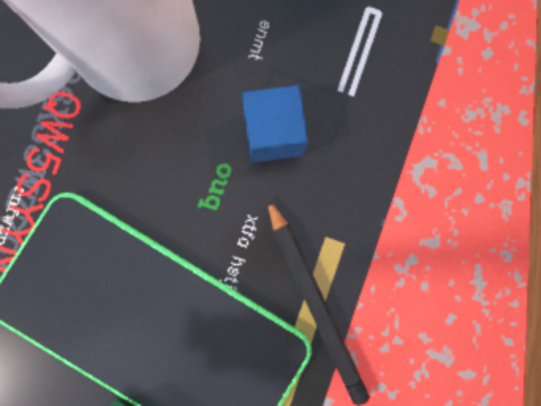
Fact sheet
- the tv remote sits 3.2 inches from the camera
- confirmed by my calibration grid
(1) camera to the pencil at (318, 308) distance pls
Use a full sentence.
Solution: In camera coordinates, the pencil at (318, 308) has a depth of 7.2 inches.
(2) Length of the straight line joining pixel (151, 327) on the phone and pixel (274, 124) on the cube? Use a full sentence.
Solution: The Euclidean distance from pixel (151, 327) on the phone to pixel (274, 124) on the cube measures 4.5 inches.
